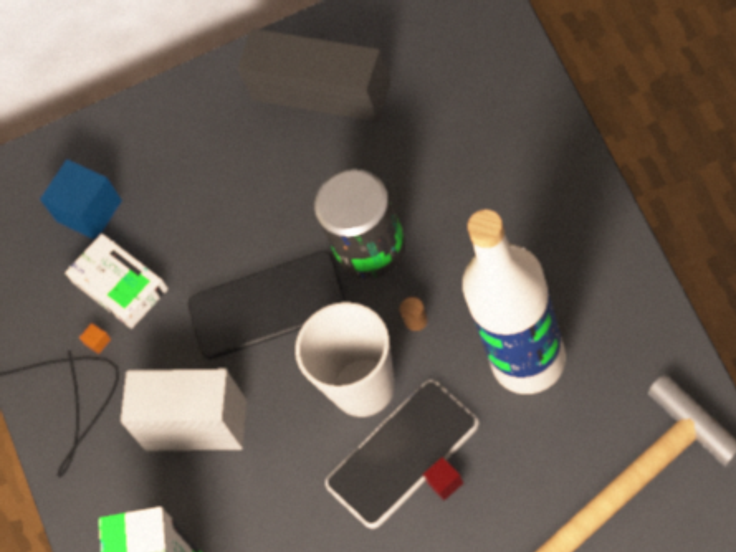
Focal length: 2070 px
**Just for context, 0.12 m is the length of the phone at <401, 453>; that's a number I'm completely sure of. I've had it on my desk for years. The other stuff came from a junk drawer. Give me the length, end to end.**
0.12 m

